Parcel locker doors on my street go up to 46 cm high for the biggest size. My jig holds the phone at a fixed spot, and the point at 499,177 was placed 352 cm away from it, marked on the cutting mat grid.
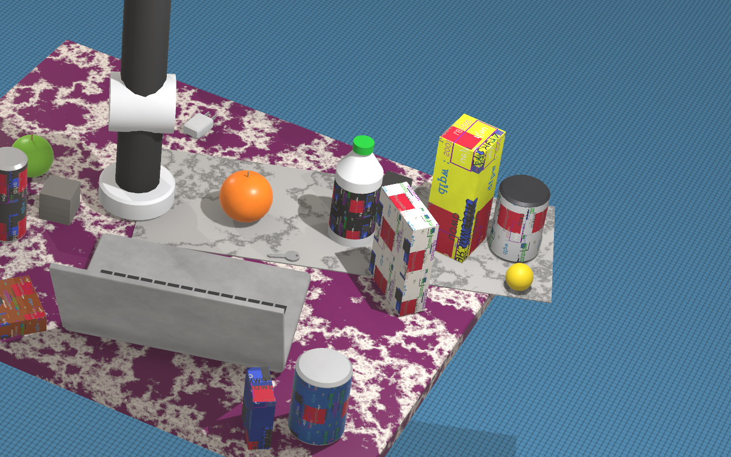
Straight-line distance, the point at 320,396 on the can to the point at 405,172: 47 cm.
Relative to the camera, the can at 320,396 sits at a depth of 206 cm.
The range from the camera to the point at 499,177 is 352 cm.
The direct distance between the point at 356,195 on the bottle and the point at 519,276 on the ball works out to 19 cm.
